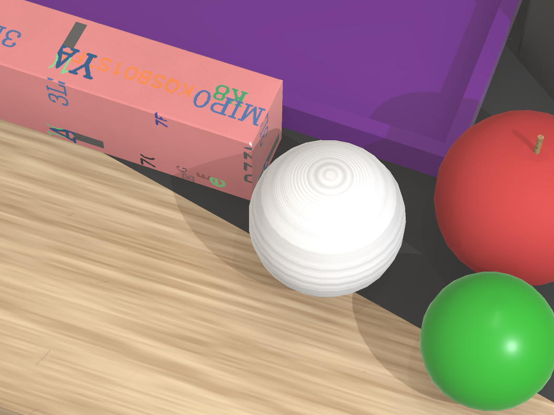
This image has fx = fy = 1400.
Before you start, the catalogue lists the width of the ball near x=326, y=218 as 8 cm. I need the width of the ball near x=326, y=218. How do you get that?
Real size = 8.0 cm (your figure)
There's nothing to calculate: the width is 8.0 cm.
